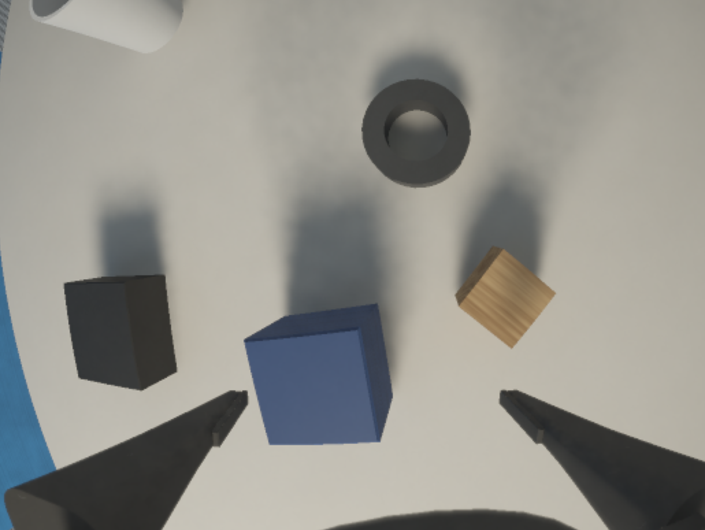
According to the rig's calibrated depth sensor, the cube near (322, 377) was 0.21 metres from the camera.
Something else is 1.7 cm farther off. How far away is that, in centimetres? Going by the figure you gave, it's 22.7 cm.
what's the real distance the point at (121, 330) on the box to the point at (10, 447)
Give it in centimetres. It comes to 52.9 cm.
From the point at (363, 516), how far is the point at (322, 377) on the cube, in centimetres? Straight line: 17.2 cm.
